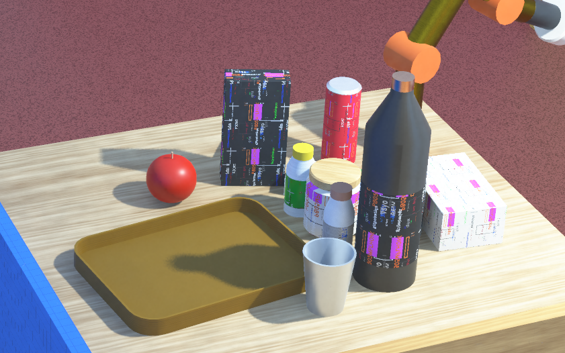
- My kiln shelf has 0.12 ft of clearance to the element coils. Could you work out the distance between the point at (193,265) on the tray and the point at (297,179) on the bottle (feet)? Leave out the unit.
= 0.7
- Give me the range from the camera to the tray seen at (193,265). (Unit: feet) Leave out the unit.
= 8.7
